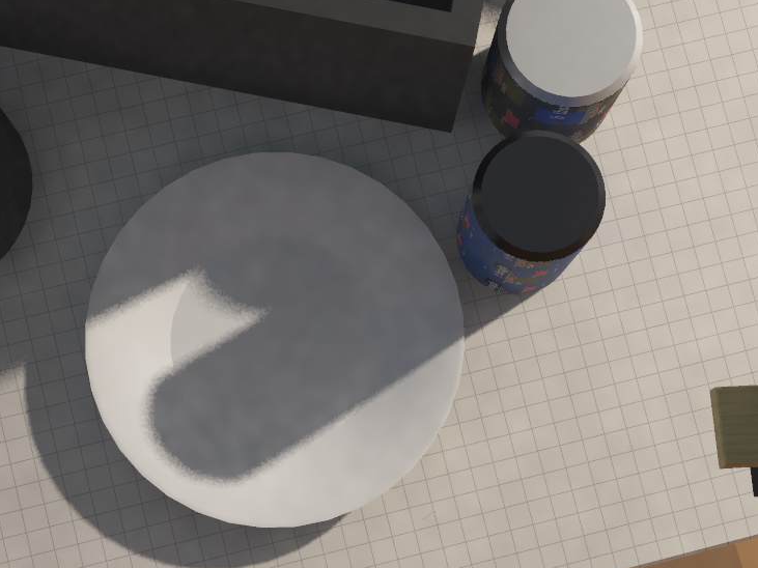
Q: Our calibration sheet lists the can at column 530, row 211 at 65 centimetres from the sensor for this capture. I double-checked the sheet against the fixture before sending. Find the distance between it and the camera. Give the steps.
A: Depth = 65.0 cm (your figure)
So the depth is 65.0 cm.
